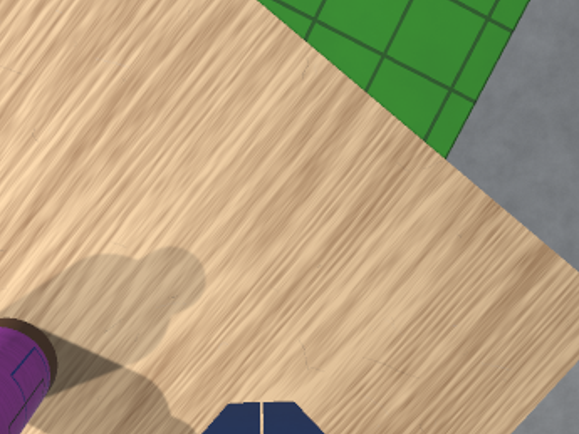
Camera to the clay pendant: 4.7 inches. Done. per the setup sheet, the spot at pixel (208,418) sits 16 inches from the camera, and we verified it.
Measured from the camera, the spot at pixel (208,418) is 16 inches away.
